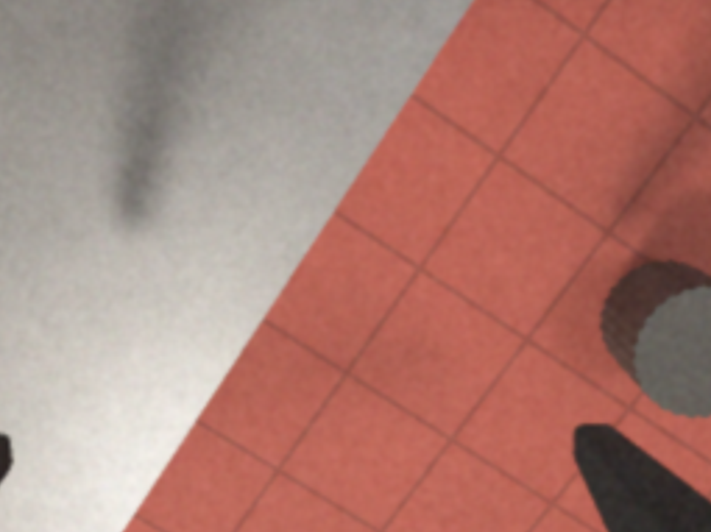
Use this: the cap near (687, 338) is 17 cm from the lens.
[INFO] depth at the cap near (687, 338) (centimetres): 17
